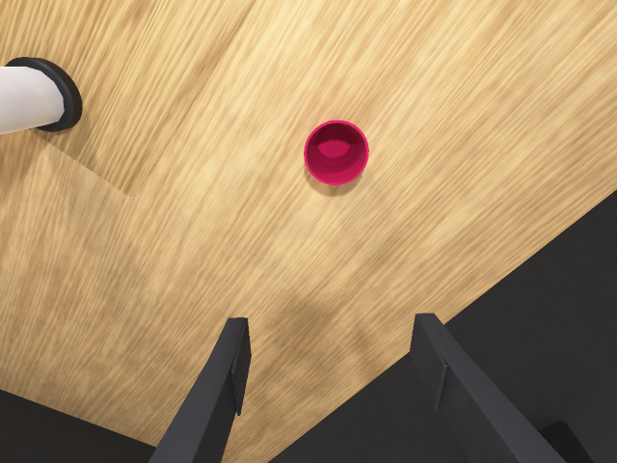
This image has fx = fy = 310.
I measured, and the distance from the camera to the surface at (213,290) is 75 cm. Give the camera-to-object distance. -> 75 cm
